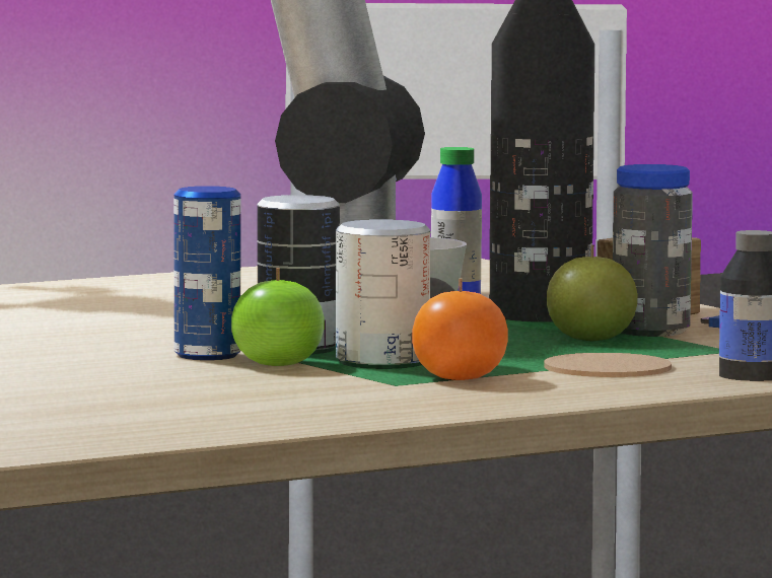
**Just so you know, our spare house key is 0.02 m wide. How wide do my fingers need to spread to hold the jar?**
around 0.06 m

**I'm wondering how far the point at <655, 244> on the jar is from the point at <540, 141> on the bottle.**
around 0.15 m

